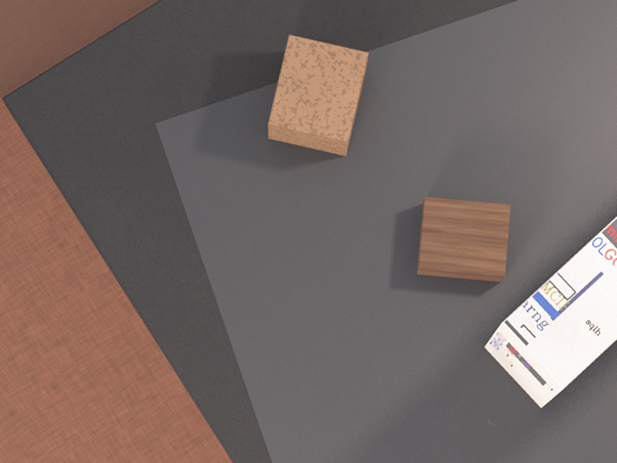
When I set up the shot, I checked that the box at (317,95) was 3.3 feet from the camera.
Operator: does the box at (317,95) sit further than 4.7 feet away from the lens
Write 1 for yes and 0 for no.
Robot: 0
